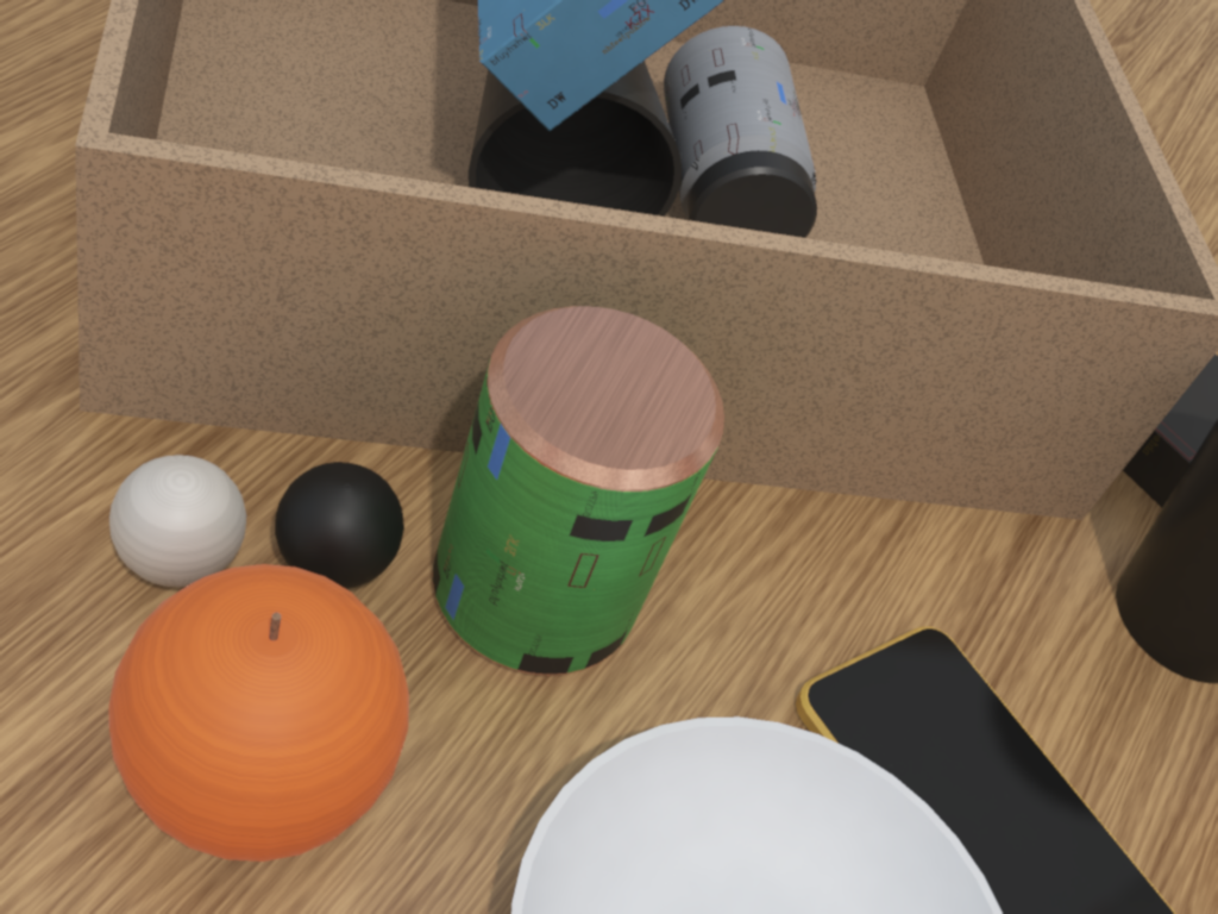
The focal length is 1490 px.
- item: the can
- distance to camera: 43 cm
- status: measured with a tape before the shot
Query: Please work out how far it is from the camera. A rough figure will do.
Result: 43 cm
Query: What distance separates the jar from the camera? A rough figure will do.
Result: 64 cm
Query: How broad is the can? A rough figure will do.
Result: 7 cm
